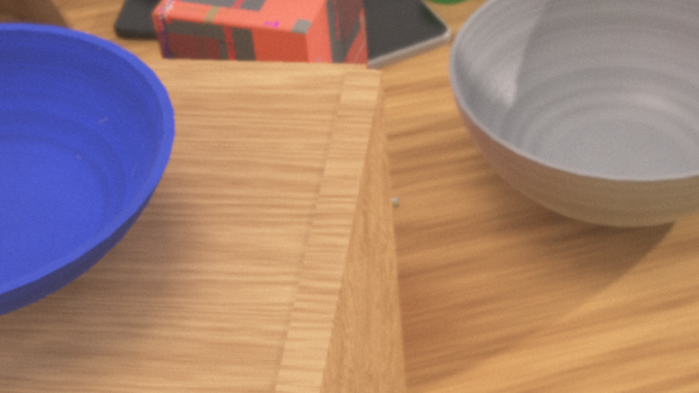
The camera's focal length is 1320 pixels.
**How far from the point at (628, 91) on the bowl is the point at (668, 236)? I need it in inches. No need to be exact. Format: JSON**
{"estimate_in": 5}

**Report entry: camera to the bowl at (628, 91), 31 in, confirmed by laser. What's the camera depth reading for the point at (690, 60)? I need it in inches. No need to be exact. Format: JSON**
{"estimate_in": 31}

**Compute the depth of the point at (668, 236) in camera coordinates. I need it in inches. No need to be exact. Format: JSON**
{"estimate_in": 28}

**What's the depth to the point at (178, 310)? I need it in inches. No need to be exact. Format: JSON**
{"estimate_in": 14}

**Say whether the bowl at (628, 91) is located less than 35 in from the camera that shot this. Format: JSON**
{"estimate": true}

